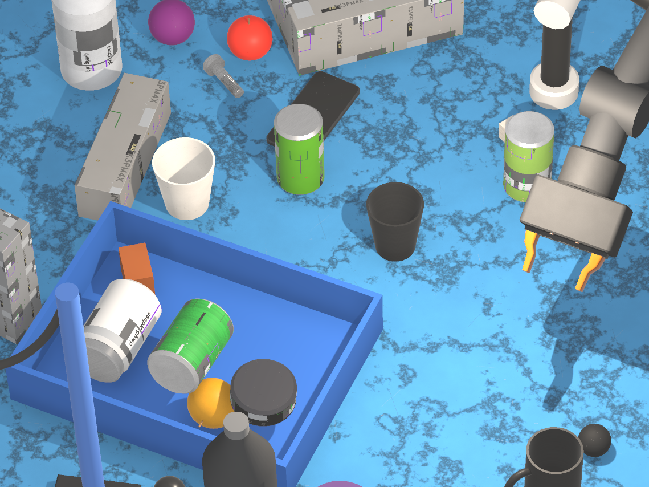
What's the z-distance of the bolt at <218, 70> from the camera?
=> 4.41 m
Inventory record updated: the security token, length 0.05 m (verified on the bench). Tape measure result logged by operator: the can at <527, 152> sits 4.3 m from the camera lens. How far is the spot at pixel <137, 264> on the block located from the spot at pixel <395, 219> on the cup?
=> 0.37 m
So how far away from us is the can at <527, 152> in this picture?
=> 4.3 m
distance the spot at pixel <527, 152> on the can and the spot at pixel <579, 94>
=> 0.25 m
